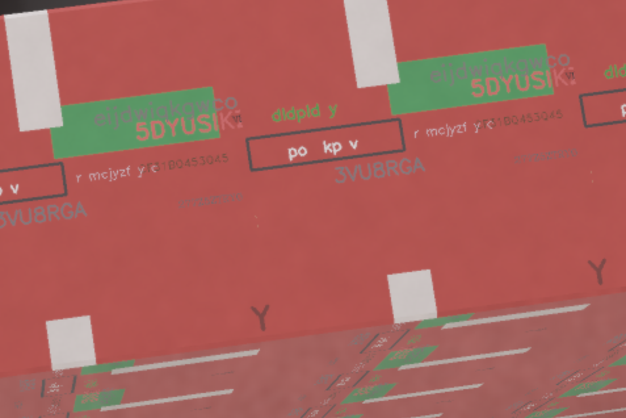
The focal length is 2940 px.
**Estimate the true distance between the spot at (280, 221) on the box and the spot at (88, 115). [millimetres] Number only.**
34

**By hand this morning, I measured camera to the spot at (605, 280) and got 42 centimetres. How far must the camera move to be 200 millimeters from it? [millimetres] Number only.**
220

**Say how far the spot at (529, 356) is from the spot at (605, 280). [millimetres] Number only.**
72

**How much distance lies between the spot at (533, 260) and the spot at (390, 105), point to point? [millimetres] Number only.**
30

